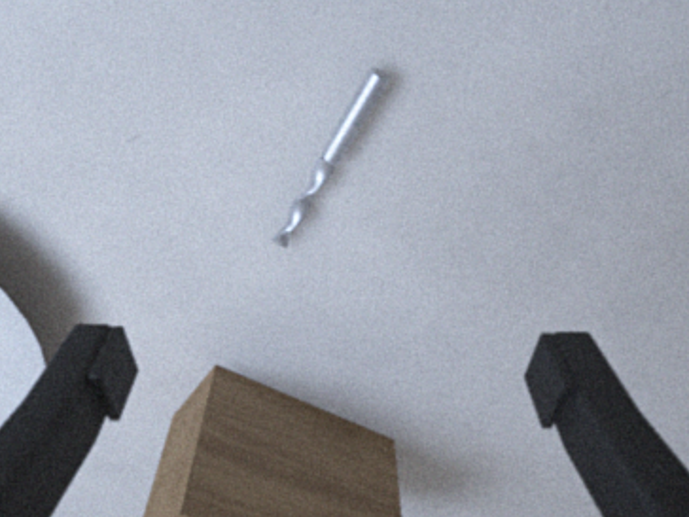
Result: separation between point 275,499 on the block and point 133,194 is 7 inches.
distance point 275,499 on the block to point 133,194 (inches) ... 7
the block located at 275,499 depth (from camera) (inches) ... 11
